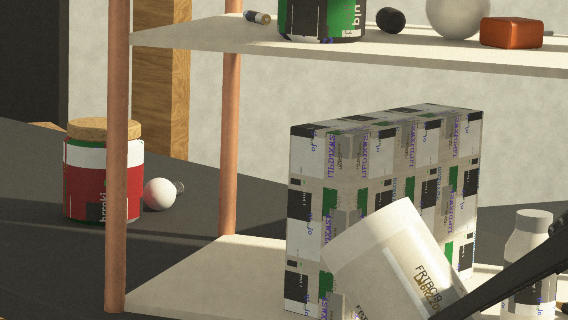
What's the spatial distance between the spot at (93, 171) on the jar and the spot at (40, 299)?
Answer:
274 mm
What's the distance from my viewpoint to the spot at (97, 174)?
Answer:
1457 mm
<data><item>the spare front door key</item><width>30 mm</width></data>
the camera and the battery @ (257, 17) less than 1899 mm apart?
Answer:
yes
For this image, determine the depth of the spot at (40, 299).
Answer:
1206 mm
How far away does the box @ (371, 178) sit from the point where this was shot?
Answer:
1141 mm
